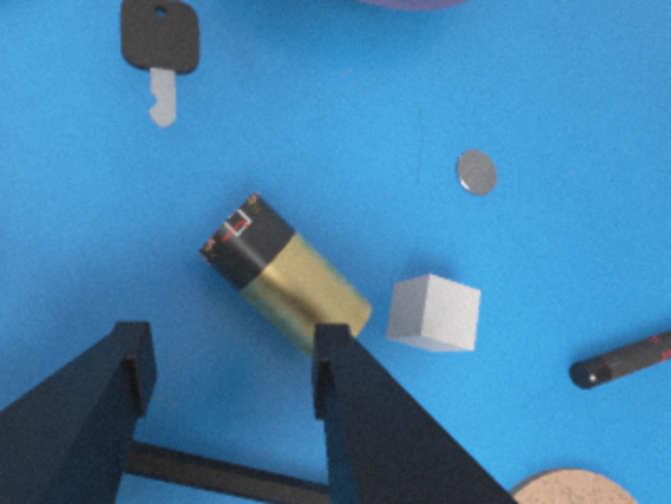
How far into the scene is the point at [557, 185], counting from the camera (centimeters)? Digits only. 22.9
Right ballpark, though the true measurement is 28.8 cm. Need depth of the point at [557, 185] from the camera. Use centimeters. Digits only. 28.8
